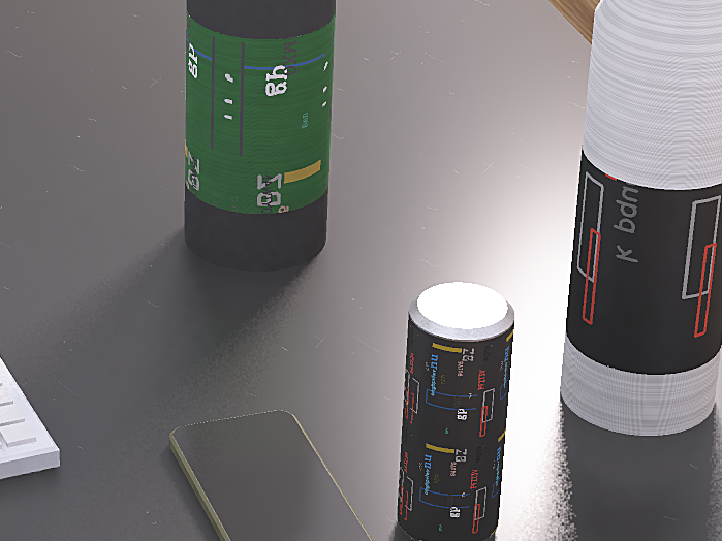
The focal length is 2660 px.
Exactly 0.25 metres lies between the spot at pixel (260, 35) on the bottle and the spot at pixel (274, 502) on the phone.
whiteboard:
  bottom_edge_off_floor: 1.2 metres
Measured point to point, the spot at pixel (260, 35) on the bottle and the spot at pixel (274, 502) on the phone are 0.25 metres apart.
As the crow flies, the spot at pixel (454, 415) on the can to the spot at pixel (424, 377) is 0.02 metres.
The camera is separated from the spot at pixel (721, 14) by 1.16 metres.
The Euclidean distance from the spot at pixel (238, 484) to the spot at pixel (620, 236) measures 0.21 metres.
